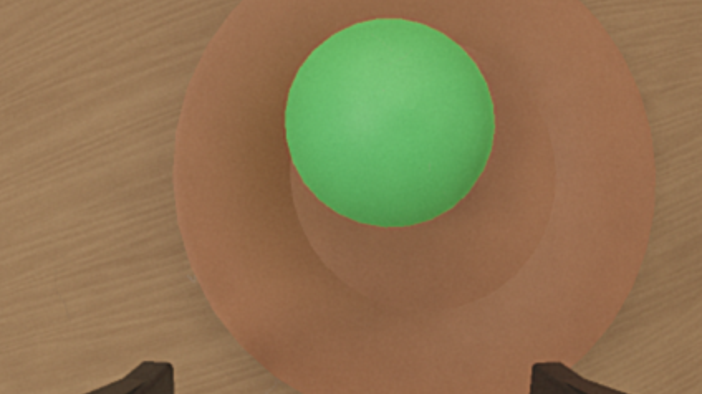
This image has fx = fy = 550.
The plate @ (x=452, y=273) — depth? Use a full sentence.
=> Measured from the camera, the plate @ (x=452, y=273) is 18 cm away.
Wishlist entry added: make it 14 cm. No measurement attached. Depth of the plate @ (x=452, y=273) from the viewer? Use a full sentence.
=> Seen from the camera, the plate @ (x=452, y=273) lies at a depth of 18 cm.
